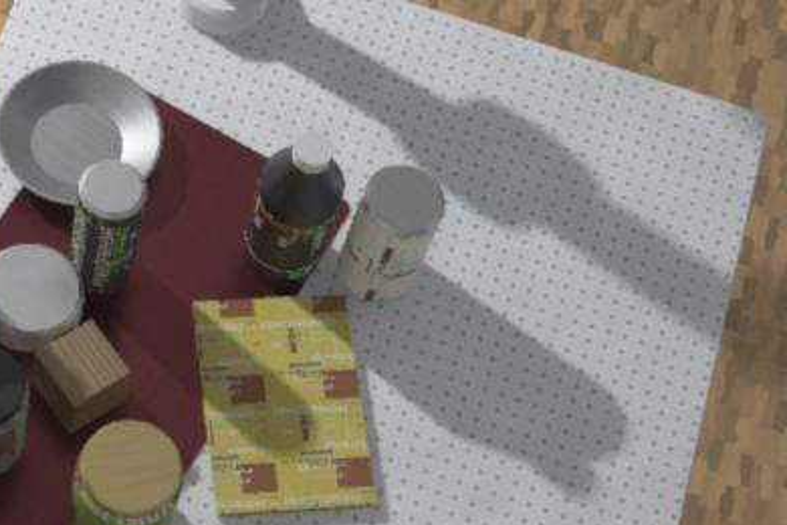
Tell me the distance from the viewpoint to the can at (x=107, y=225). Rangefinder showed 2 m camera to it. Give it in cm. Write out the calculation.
Depth ≈ 200.0 cm (given)
No estimate is needed, so the answer is 200.0 cm.
